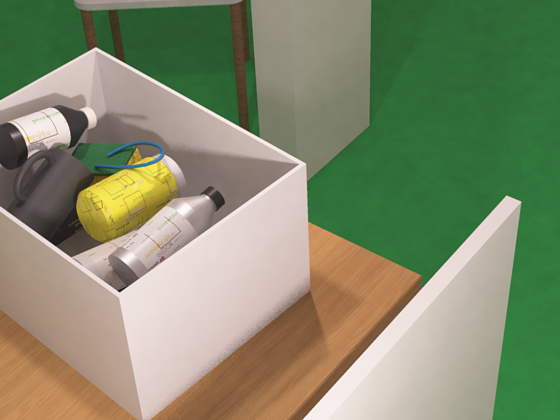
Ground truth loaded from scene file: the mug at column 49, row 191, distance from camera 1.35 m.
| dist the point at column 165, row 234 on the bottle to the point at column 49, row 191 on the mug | 0.18 m. |
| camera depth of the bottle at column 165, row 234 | 1.27 m. |
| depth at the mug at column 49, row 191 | 1.35 m. |
